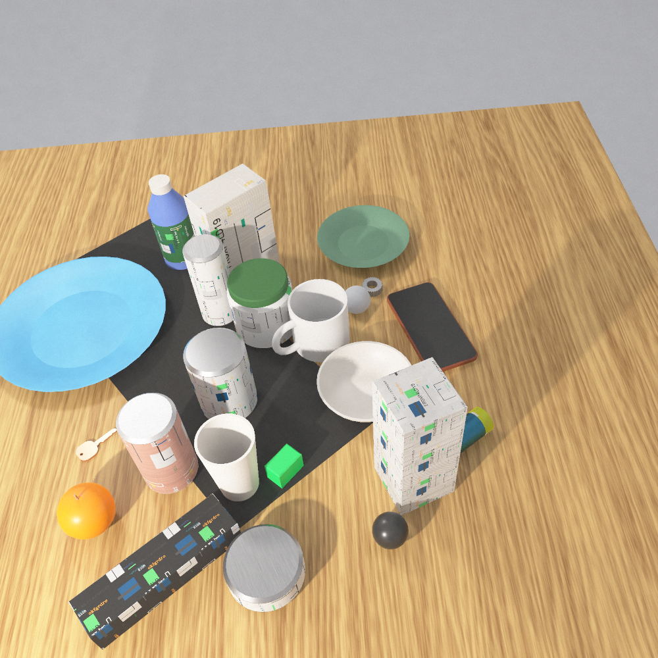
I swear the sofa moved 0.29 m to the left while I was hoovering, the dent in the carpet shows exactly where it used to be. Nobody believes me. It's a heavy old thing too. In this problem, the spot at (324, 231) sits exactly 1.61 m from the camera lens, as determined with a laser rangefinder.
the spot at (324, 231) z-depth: 1.61 m
